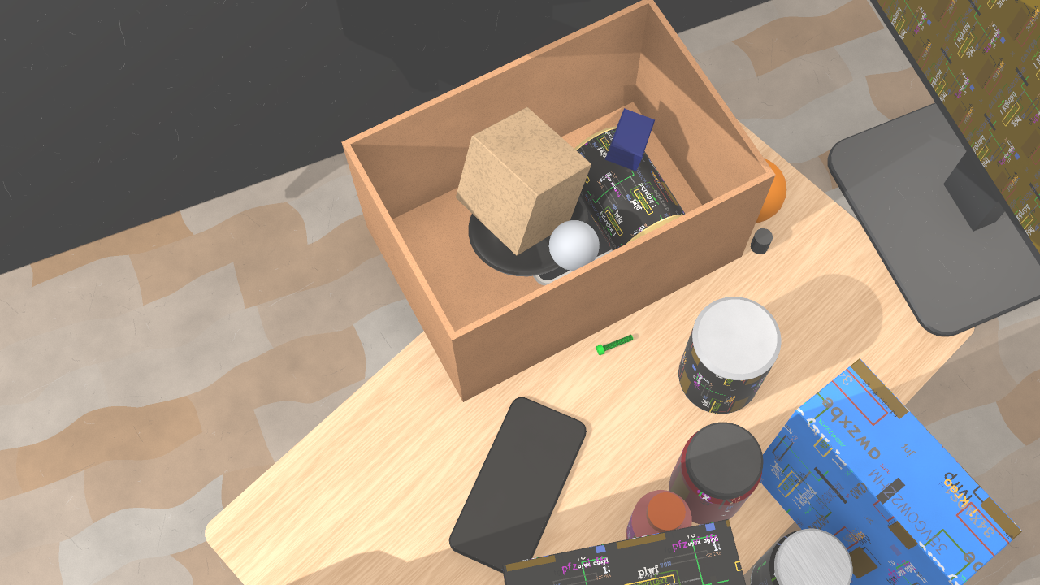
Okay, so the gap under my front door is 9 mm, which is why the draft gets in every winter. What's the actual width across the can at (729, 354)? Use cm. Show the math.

Distance from the camera ≈ 99.5 cm
Edges: (690, 332), (765, 377)
Span in pixels = √((765 - 690)² + (377 - 332)²) = 87 px
Focal length ≈ 1200 px
Physical span = distance from the camera × span in pixels / focal length = 99.5 × 87 / 1200 = 7.2 cm
